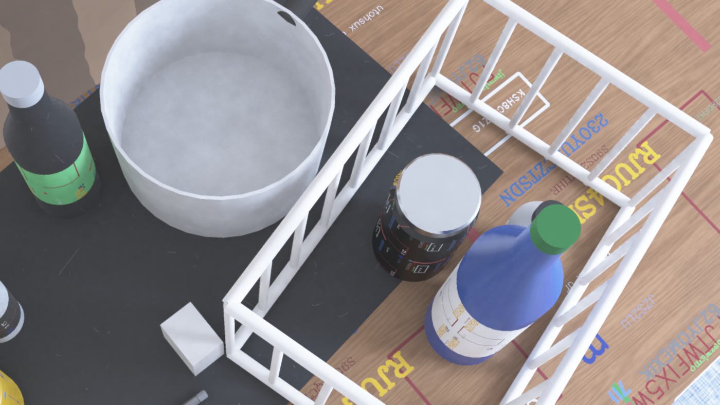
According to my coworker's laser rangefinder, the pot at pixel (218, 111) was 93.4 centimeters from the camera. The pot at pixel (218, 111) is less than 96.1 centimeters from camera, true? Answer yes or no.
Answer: Yes.
